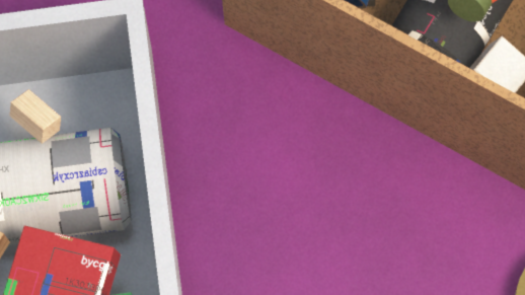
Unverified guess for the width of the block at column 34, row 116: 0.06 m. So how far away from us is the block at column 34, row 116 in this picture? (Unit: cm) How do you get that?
True size: about 2.4 cm
Opposite edges: (25, 128), (46, 103)
Size in pixels = sqrt((46 - 25)^2 + (128 - 103)^2) = 33 px
Focal length: about 2520 px
Distance = focal length * true size / size in pixels = 2520 * 2.4 / 33 = 183.3 cm
